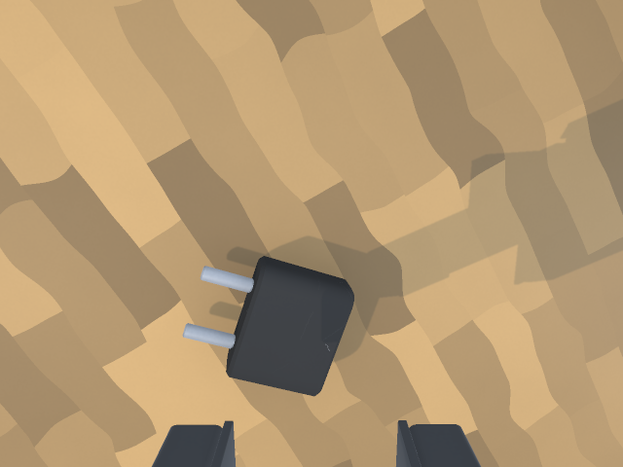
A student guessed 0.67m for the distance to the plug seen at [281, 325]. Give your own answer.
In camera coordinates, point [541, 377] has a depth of 0.166m.
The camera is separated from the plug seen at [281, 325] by 0.126m.
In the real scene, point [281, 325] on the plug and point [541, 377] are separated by 0.108m, point to point.
